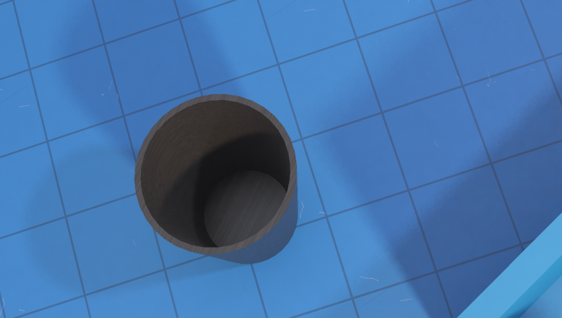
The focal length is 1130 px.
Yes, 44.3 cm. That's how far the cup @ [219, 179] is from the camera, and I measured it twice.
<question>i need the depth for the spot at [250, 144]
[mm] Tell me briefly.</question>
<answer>418 millimetres.</answer>
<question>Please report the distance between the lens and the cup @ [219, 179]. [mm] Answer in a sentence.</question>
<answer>It's 443 millimetres.</answer>
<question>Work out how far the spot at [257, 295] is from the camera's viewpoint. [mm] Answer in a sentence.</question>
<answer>The depth is 433 millimetres.</answer>
